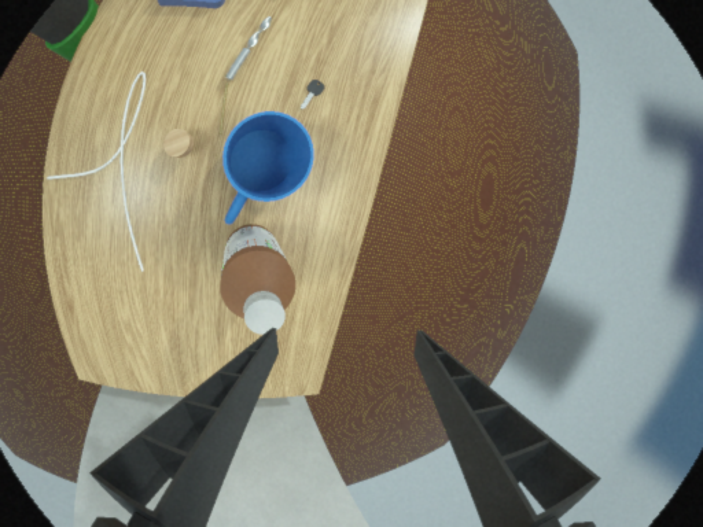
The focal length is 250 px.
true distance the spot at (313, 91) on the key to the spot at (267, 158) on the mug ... 0.106 metres
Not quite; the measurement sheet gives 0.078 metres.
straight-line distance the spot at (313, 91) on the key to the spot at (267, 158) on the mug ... 0.078 metres
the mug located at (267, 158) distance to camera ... 0.196 metres
